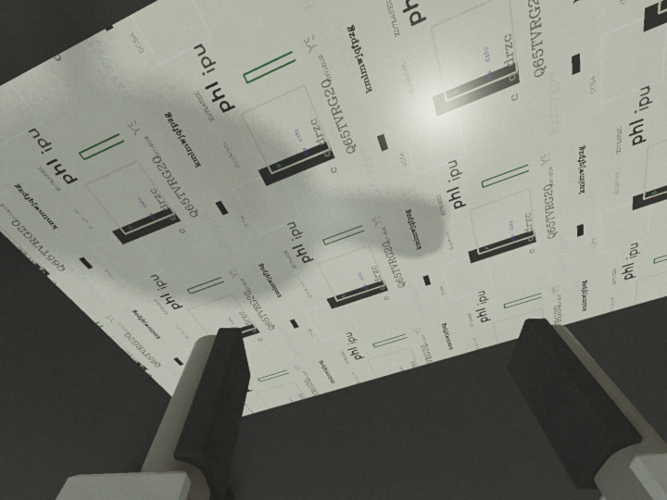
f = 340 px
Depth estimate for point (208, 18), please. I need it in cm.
around 11.6 cm
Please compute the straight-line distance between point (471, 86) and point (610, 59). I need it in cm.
around 5 cm
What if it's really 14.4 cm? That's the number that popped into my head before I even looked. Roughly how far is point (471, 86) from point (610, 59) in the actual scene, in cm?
around 5 cm
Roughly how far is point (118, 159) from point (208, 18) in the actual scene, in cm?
around 6.6 cm
